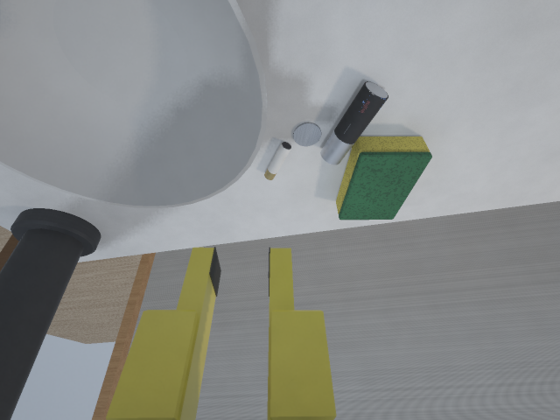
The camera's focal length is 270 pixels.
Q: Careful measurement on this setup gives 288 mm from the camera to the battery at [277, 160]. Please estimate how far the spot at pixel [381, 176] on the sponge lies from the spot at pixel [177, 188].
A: Around 204 mm
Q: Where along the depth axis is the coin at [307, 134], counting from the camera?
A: Around 273 mm
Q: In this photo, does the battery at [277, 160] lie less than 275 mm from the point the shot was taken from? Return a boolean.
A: False
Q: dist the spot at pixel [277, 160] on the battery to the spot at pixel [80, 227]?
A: Around 297 mm
